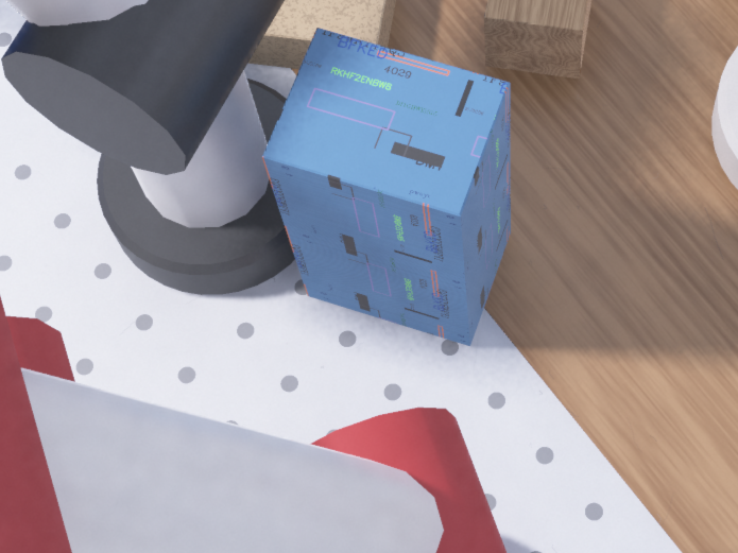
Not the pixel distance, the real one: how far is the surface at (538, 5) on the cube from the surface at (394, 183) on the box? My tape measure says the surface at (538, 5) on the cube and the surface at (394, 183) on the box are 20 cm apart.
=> 20 cm
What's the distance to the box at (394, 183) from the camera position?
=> 67.8 cm
